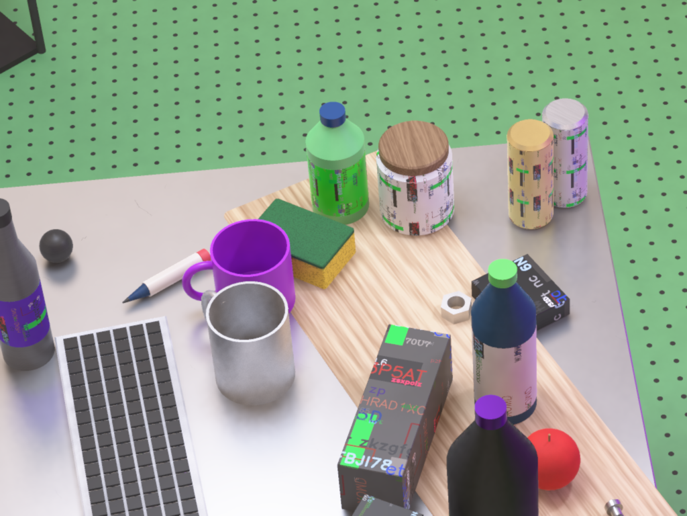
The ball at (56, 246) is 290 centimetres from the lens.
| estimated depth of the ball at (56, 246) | 290 centimetres |
